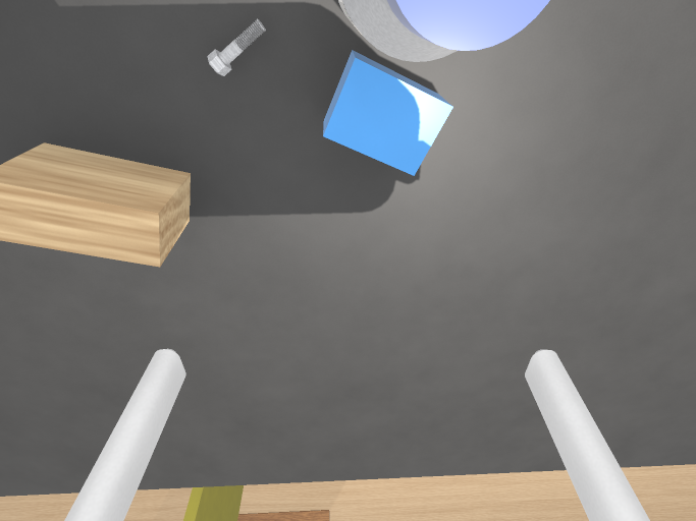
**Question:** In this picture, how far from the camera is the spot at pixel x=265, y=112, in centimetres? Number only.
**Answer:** 20.2

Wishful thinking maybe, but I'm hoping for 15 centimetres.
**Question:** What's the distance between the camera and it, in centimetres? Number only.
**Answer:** 20.2

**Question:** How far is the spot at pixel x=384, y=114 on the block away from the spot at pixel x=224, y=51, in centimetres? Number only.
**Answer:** 8

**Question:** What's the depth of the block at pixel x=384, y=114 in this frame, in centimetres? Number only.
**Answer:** 17.6

